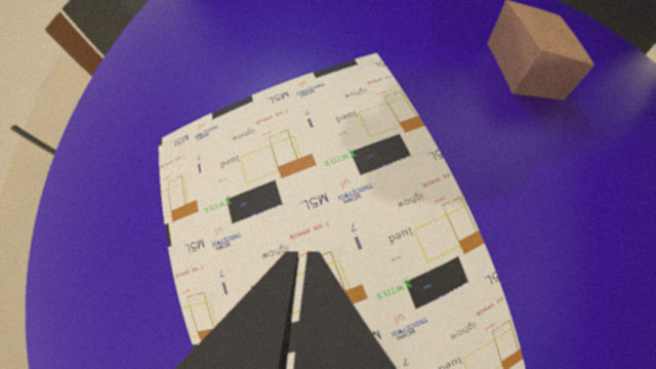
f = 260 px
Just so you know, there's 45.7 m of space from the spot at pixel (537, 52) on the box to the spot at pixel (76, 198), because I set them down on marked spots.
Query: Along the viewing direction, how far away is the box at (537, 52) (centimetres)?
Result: About 13.4 cm
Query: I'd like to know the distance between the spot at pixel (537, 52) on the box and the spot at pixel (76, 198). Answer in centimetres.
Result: That 45.7 m doesn't fit this picture. I'd estimate 45.7 cm.
